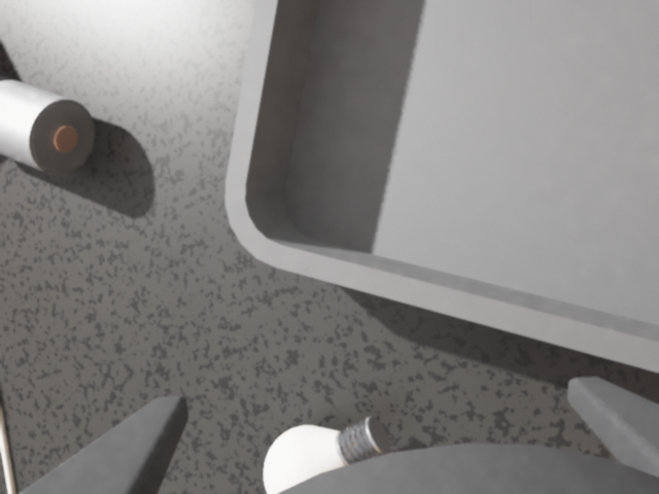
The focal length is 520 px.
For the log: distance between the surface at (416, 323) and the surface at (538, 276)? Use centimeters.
4
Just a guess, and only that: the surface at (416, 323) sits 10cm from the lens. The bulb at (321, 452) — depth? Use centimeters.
18
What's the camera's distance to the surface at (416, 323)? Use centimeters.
19
